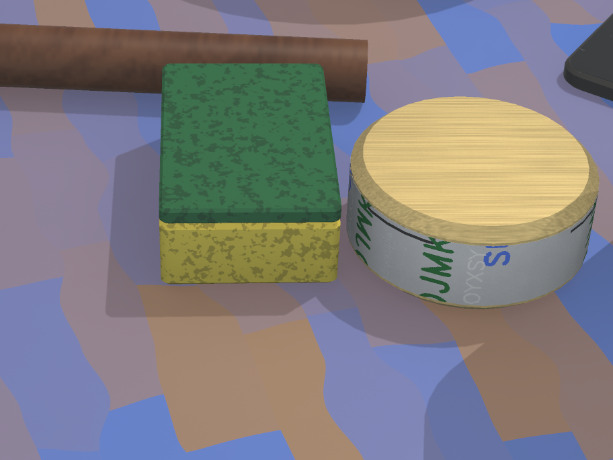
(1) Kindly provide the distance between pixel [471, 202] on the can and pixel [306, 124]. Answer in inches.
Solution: Going straight from pixel [471, 202] on the can to pixel [306, 124] covers 2.8 in.
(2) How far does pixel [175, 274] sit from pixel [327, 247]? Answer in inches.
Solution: The vector from pixel [327, 247] to pixel [175, 274] has a length of 2 in.
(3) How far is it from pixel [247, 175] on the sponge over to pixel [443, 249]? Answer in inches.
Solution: The vector from pixel [247, 175] on the sponge to pixel [443, 249] has a length of 2.8 in.
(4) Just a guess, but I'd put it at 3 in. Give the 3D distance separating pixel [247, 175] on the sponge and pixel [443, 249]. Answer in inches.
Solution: The 3D distance between pixel [247, 175] on the sponge and pixel [443, 249] comes to 2.8 in.
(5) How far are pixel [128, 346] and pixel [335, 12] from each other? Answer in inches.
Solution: Measured point to point, pixel [128, 346] and pixel [335, 12] are 9.1 in apart.
